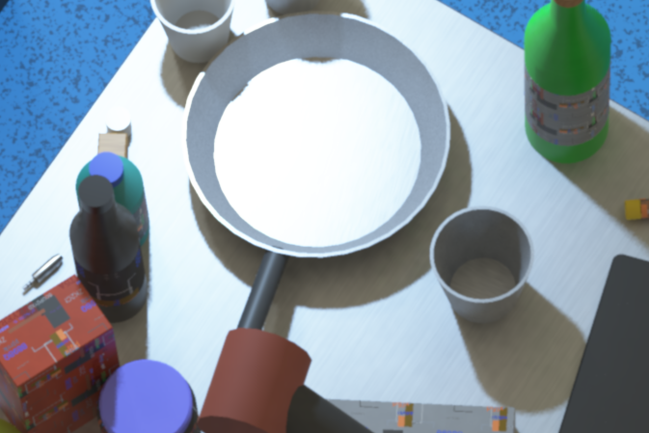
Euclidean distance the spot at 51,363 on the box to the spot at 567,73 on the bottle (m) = 0.51
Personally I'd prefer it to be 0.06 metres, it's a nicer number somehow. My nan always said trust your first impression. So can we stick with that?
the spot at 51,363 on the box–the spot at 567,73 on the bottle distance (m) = 0.51
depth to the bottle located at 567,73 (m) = 4.94
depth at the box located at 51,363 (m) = 4.87
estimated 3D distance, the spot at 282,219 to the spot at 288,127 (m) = 0.09
